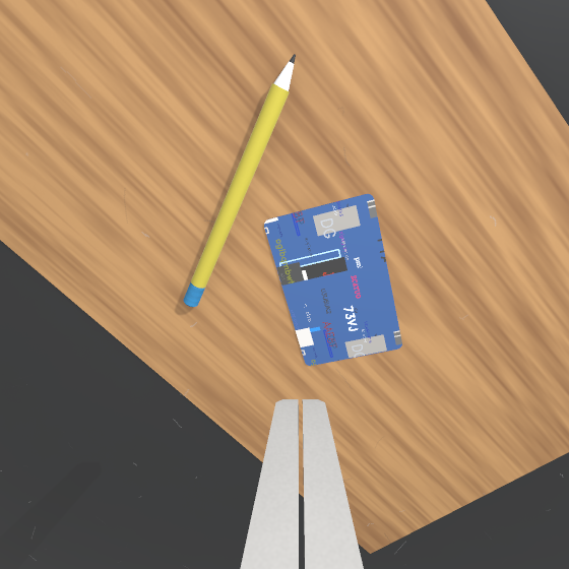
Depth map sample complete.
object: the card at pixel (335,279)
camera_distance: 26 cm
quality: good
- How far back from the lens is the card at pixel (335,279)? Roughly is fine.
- 26 cm
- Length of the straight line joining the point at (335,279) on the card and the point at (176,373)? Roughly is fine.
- around 14 cm
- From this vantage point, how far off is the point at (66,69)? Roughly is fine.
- around 23 cm
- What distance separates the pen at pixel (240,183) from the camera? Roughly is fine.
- around 23 cm
